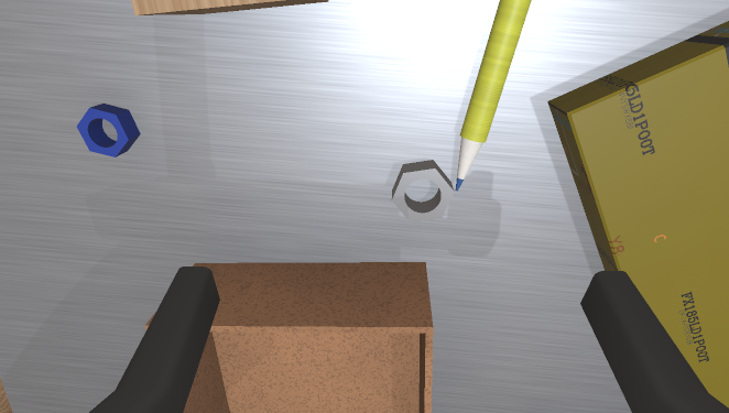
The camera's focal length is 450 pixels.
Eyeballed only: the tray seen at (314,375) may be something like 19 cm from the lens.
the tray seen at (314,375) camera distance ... 20 cm
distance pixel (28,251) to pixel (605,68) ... 24 cm
